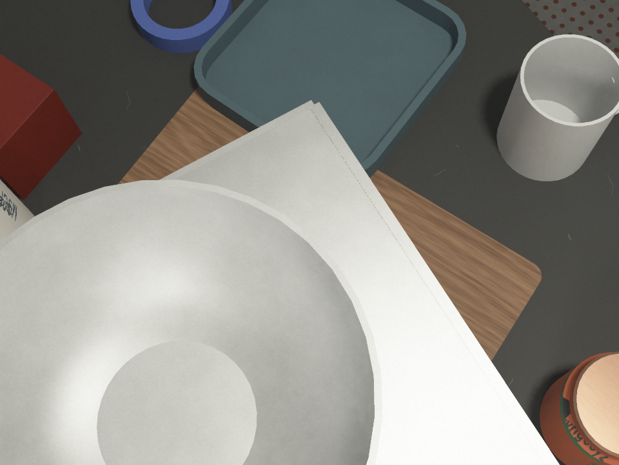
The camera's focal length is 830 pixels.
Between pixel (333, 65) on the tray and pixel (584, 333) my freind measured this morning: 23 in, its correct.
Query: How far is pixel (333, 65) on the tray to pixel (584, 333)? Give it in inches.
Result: 23 in
